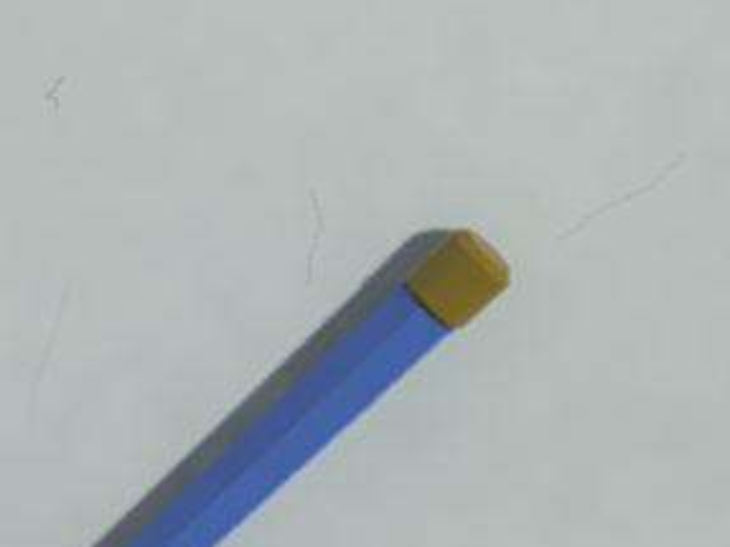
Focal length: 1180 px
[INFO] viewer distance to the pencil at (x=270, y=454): 134 millimeters
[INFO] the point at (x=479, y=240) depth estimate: 129 millimeters
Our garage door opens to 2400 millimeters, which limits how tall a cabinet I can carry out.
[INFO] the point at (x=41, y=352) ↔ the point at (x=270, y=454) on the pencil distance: 29 millimeters
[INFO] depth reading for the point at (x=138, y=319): 134 millimeters
